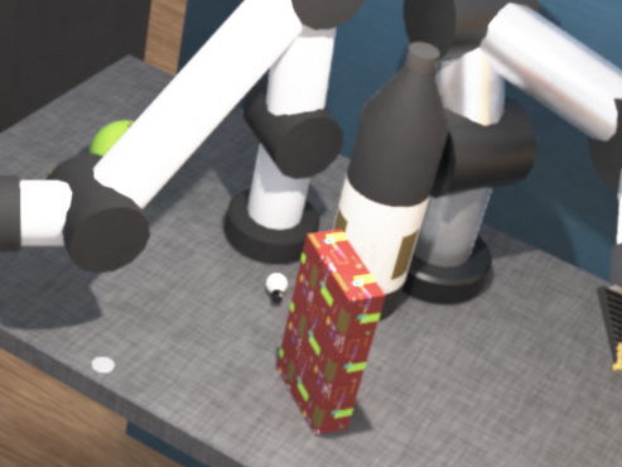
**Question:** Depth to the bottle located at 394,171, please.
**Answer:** ~1.3 meters.

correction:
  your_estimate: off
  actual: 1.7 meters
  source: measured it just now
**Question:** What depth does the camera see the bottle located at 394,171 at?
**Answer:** 1.7 meters.

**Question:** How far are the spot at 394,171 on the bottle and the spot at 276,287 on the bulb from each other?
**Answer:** ~0.26 meters.

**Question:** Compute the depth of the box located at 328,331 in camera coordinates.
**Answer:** ~1.59 meters.

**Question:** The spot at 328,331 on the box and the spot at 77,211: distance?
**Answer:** ~0.33 meters.

